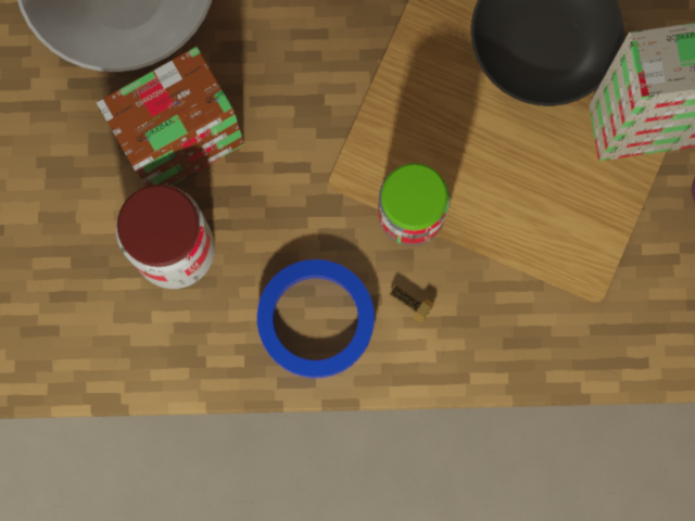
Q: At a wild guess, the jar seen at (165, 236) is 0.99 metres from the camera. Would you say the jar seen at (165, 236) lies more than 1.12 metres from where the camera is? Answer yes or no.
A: yes
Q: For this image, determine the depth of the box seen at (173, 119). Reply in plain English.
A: About 1.63 metres from the camera.
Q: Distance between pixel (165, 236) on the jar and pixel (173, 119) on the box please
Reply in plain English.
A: Around 0.1 metres.
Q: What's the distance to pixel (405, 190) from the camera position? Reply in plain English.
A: 1.68 metres from the camera.
